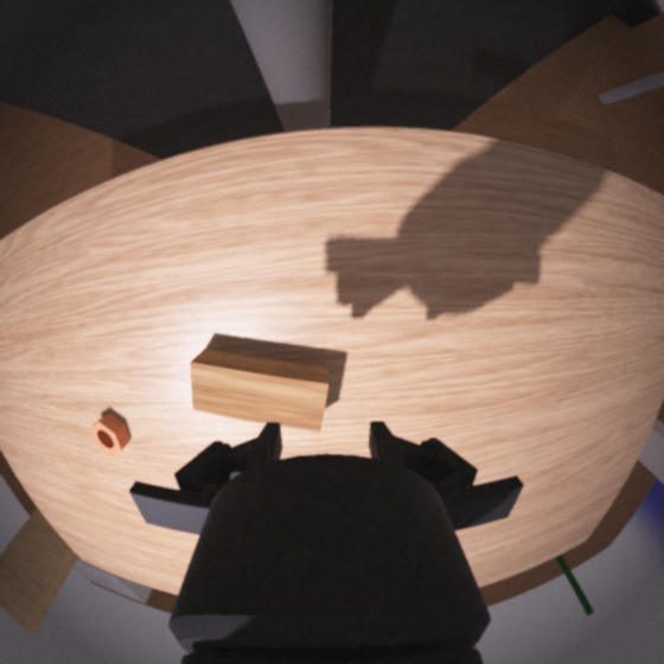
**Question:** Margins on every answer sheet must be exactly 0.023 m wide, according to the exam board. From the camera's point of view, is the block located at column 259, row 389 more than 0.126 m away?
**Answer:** Yep

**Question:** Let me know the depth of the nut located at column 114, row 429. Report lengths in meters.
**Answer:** 0.191 m

